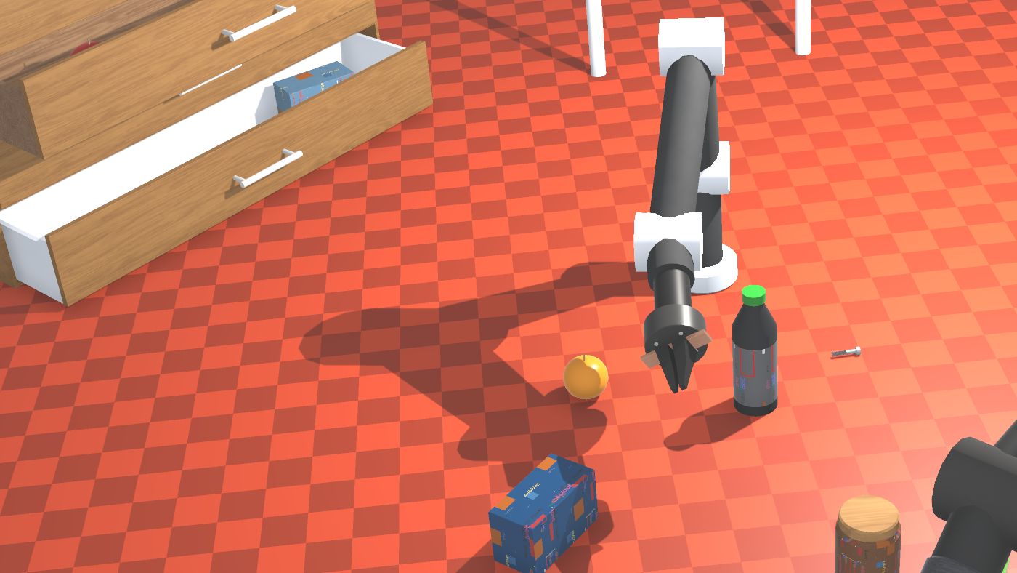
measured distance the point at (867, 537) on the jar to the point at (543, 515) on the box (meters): 0.38
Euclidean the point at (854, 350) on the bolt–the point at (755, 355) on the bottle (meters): 0.21
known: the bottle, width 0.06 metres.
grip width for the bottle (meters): 0.06
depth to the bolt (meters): 2.45
